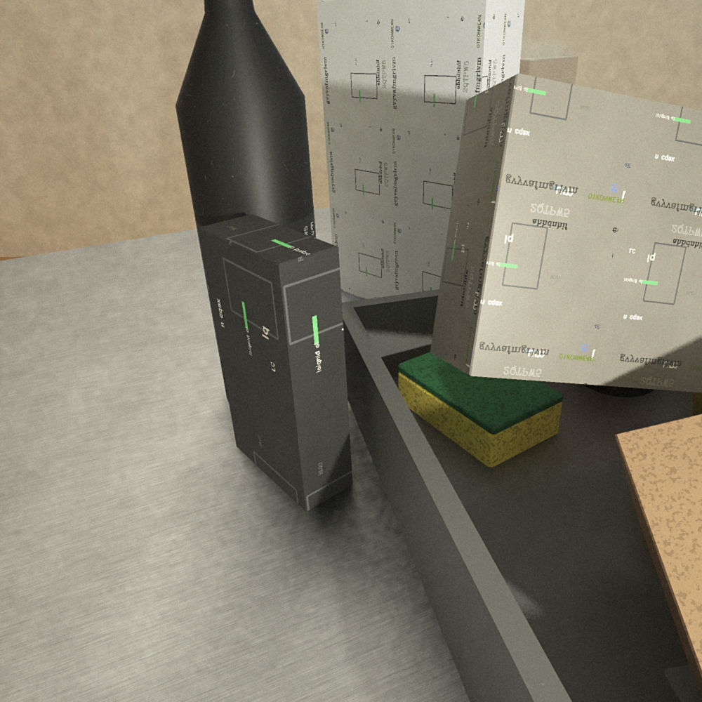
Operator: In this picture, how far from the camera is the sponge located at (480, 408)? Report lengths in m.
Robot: 0.419 meters.
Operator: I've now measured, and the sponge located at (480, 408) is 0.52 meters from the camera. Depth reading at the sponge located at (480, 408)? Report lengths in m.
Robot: 0.52 meters.
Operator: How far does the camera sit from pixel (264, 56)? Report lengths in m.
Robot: 0.476 meters.
